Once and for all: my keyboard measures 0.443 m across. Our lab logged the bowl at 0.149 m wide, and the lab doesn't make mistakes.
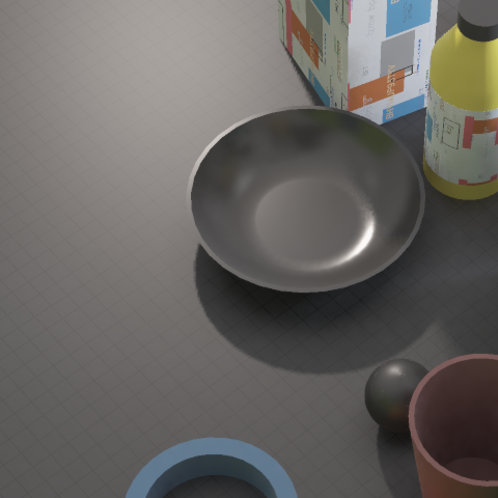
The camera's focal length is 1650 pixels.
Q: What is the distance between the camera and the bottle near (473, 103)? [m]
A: 0.994 m
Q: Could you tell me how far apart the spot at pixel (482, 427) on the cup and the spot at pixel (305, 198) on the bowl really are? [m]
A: 0.215 m
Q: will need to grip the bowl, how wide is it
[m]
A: 0.149 m
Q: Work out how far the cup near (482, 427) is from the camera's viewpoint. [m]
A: 0.931 m
